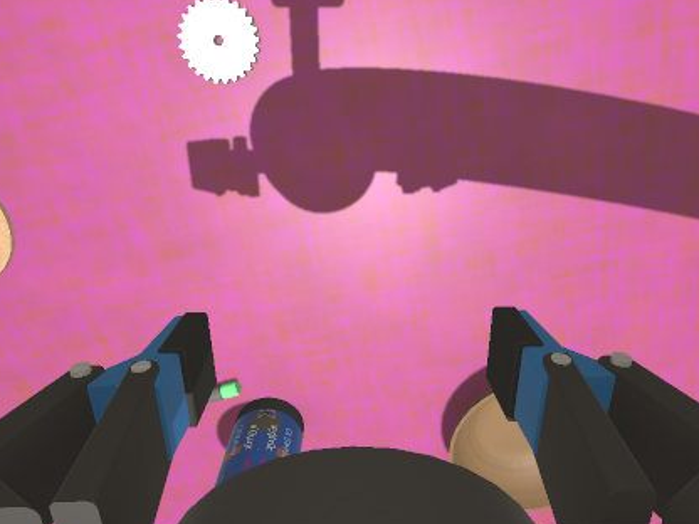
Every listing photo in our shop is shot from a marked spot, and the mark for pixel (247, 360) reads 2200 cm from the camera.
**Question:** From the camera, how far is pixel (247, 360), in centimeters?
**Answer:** 2200 cm can't be right. It looks like about 37.8 cm.

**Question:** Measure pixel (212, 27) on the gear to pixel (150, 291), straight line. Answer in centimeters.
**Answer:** 20.1 cm

